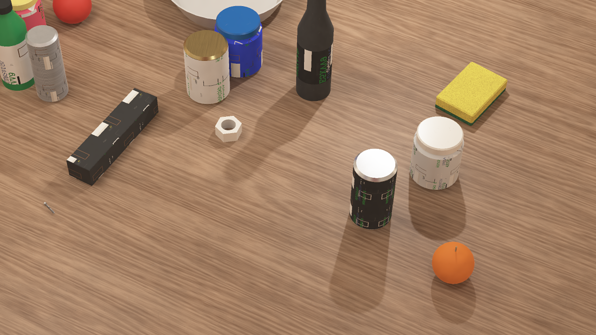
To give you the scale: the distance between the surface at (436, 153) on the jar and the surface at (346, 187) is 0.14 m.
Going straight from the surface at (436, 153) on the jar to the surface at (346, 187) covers 0.14 m.
